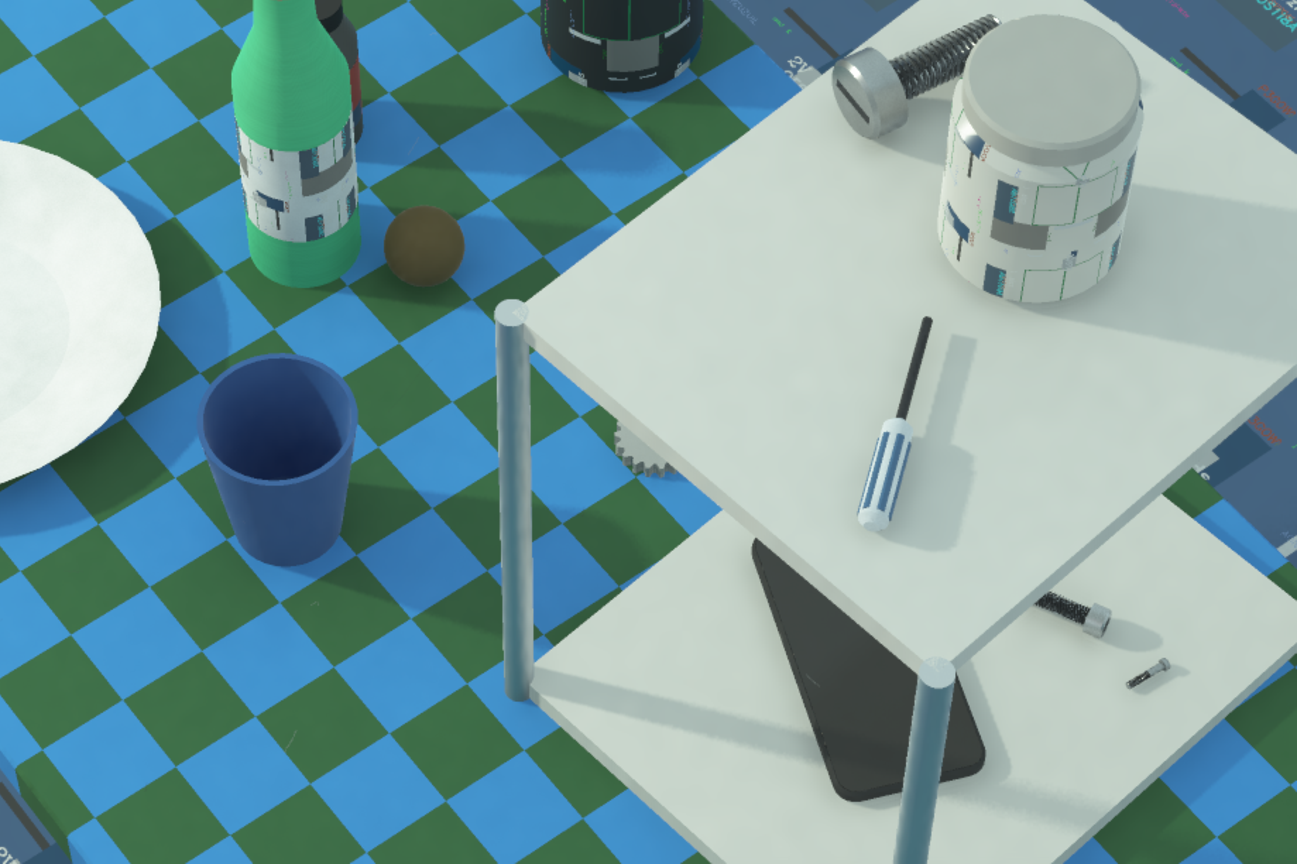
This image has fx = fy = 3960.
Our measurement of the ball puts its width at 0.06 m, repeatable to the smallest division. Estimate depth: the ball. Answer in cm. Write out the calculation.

Physical size = 6.0 cm (from the question)
Edge pixels: (384, 245), (463, 245)
Size in the image = 463 - 384 = 79 px
Depth = focal length · physical size / size in the image = 3960 · 6.0 / 79 = 300.8 cm
